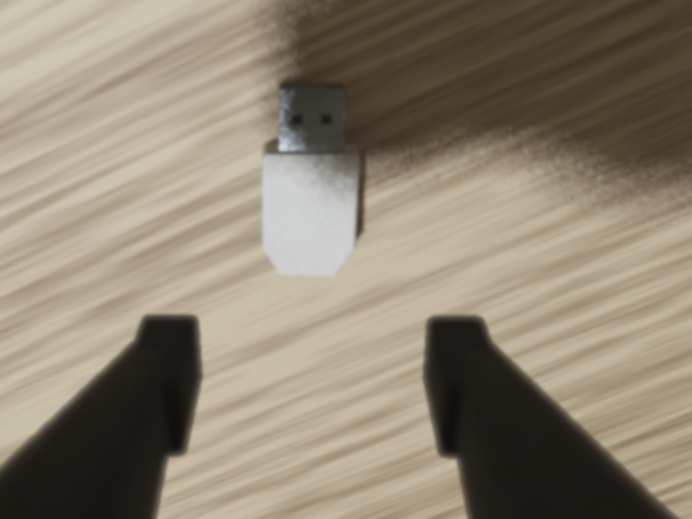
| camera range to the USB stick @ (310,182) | 15.2 cm. |
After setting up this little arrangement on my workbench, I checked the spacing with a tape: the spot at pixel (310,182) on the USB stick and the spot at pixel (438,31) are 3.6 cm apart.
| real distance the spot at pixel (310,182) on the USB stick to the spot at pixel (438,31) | 3.6 cm. |
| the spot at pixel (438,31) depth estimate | 15 cm. |
